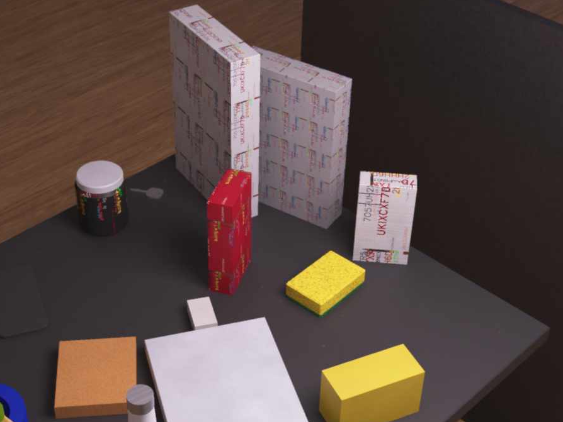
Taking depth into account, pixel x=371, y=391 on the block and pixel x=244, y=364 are 0.7 feet apart.
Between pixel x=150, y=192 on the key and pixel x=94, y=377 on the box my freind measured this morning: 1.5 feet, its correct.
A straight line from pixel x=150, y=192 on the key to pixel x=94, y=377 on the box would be 1.5 feet long.
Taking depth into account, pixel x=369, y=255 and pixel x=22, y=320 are 1.8 feet apart.
